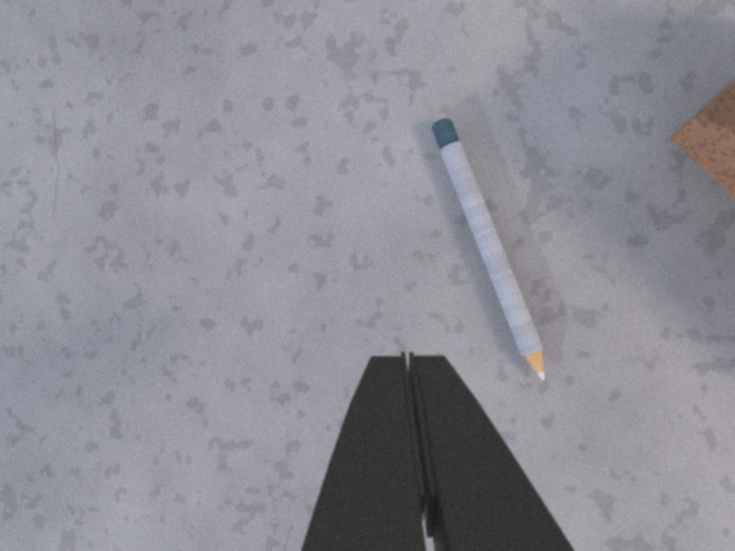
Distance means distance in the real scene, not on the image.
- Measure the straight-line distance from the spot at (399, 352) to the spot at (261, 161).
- 0.085 m.
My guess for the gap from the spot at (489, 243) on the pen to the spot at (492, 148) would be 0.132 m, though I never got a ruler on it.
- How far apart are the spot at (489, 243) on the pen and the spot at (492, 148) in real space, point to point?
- 0.033 m.
